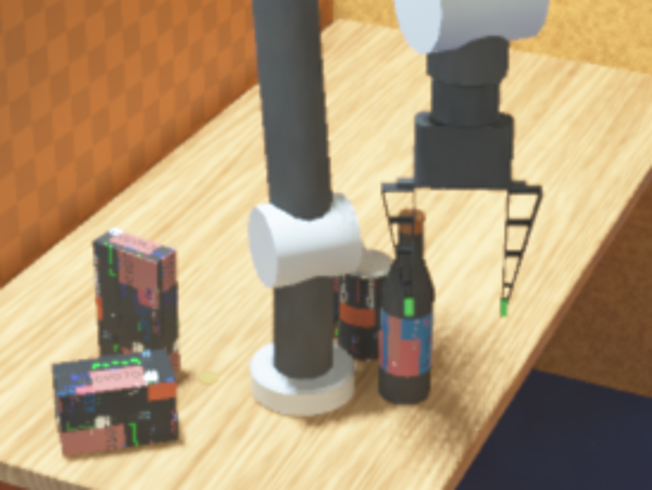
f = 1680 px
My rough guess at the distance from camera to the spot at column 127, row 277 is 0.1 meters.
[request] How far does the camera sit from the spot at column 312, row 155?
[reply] 1.79 meters
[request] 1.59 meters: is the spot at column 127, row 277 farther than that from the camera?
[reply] yes
